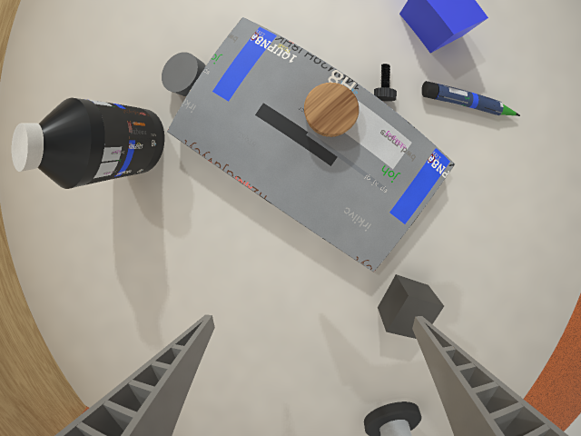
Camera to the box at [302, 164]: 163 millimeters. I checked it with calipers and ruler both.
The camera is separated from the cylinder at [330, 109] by 137 millimeters.
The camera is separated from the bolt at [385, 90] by 150 millimeters.
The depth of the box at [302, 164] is 163 millimeters.
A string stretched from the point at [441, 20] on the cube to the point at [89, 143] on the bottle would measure 225 millimeters.
